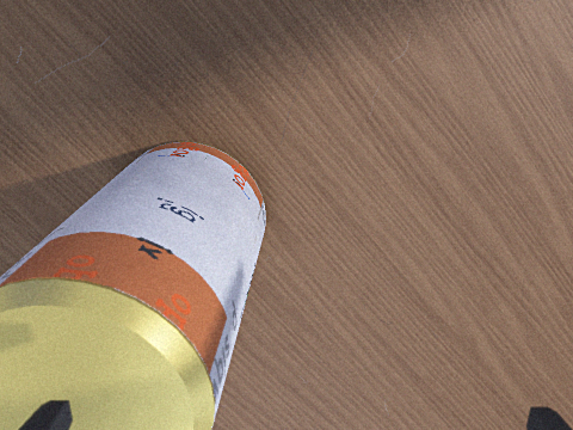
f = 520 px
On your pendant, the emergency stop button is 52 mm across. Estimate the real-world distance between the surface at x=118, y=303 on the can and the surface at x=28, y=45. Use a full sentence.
In the real scene, the surface at x=118, y=303 on the can and the surface at x=28, y=45 are separated by 147 mm, point to point.
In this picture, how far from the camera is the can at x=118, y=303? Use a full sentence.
Along the camera's viewing axis, the can at x=118, y=303 is 116 mm out.
